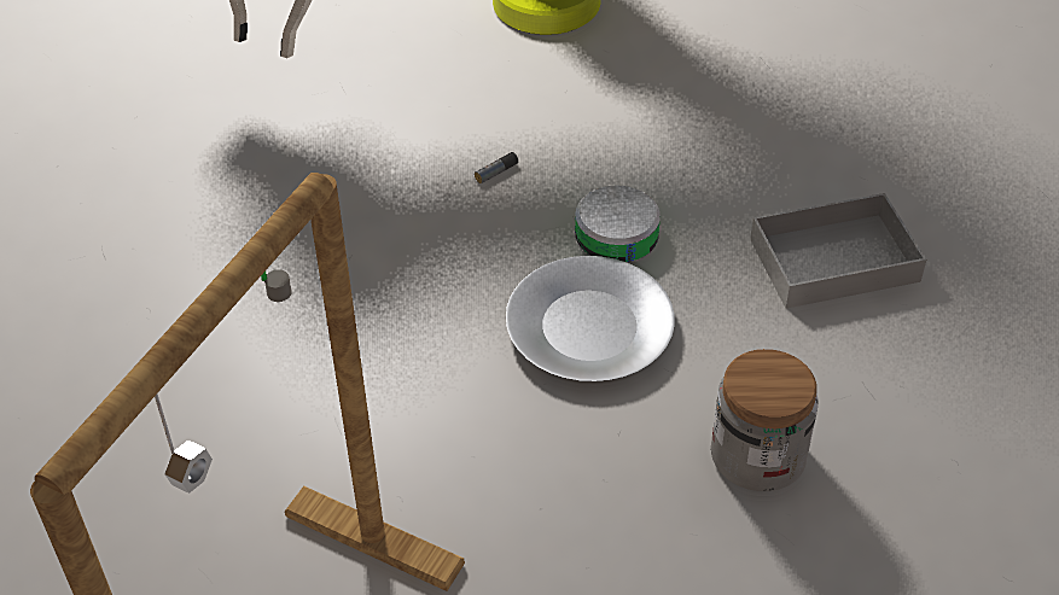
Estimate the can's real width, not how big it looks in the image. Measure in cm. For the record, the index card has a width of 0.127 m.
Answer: 8.4 cm.
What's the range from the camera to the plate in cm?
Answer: 140.4 cm.
